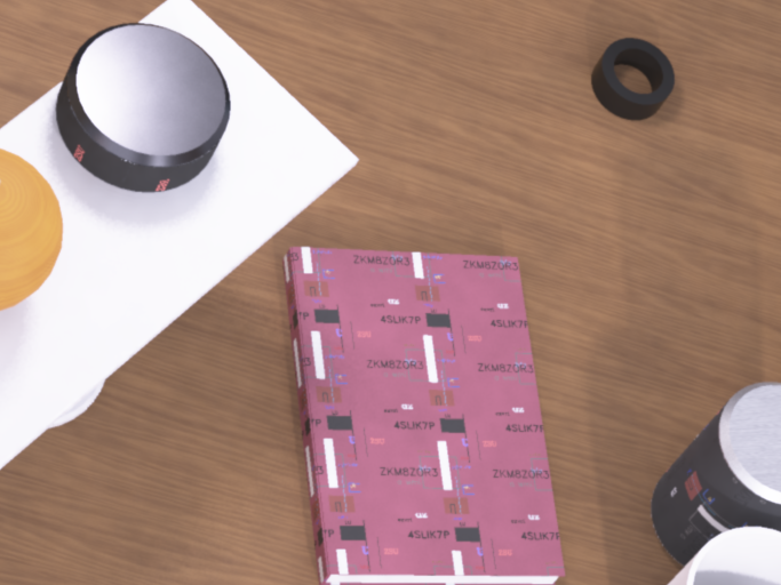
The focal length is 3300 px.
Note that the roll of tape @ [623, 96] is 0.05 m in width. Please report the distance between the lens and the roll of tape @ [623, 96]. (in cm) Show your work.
True size = 5.0 cm (from the question)
Edge pixels: (600, 57), (665, 100)
Size in the image = sqrt((665 - 600)**2 + (100 - 57)**2) = 78 px
Depth = focal length * true size / size in the image = 3300 * 5.0 / 78 = 211.5 cm
